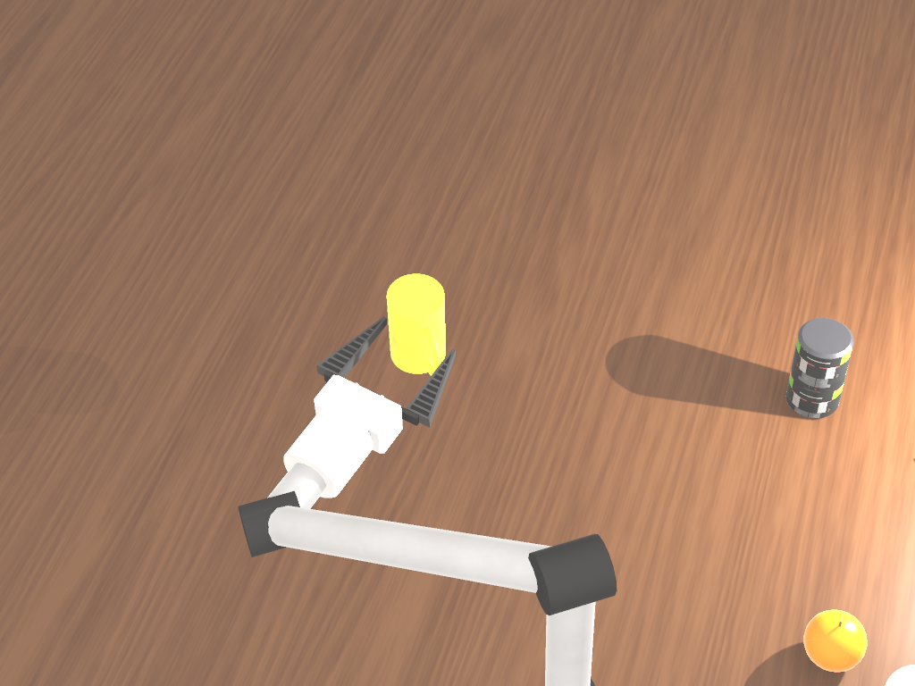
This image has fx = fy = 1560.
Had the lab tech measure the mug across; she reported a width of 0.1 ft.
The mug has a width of 0.1 ft.
